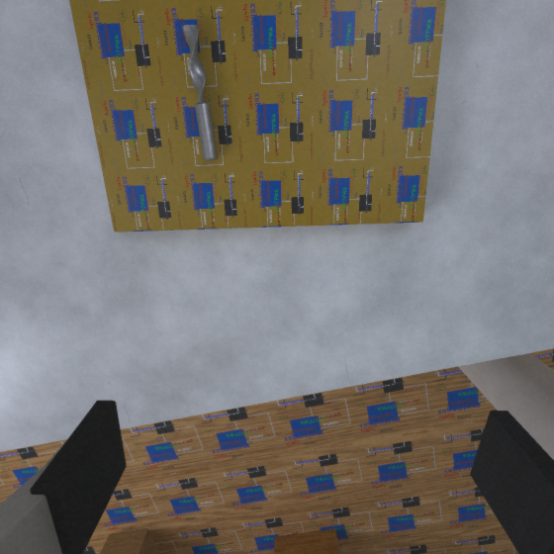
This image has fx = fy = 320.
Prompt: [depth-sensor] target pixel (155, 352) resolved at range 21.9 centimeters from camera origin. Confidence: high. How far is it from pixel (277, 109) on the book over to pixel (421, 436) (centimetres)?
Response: 100 cm

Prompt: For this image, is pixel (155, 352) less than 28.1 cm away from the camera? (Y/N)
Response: Y

